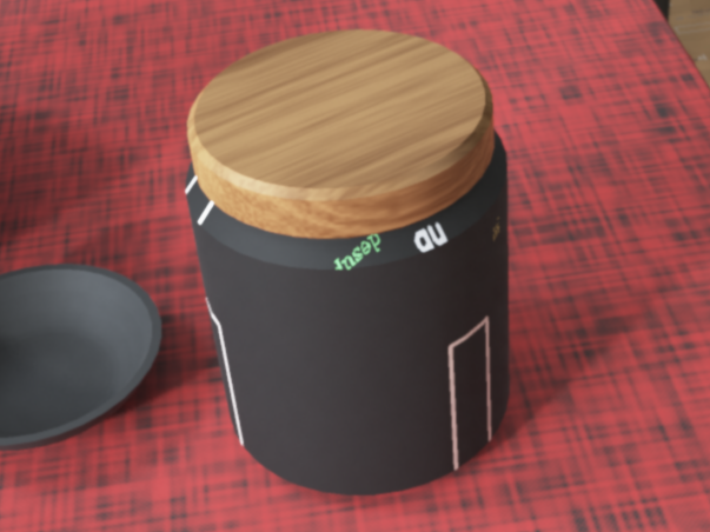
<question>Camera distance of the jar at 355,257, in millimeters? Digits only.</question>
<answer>320</answer>
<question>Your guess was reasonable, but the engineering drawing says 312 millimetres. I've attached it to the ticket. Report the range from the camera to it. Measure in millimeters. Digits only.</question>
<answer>312</answer>
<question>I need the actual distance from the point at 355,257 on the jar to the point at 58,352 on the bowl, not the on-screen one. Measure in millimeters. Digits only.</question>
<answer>146</answer>
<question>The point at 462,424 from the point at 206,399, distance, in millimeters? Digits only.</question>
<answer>87</answer>
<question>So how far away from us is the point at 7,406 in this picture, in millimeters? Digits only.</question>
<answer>403</answer>
